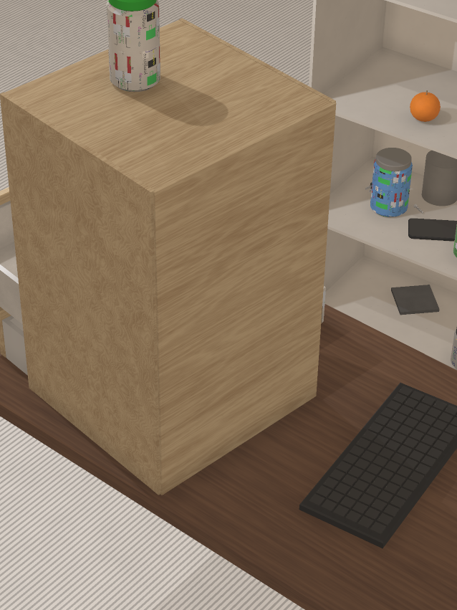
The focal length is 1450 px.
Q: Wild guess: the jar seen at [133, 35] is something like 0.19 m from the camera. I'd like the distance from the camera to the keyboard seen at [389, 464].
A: 2.04 m.
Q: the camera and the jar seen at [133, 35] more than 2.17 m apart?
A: No.
